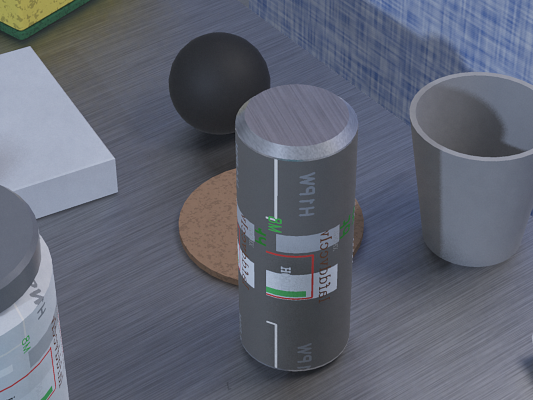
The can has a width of 5.2 cm.
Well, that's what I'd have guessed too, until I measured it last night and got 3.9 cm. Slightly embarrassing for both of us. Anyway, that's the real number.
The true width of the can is 3.9 cm.
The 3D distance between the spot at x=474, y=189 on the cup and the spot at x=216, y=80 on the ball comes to 12.6 cm.
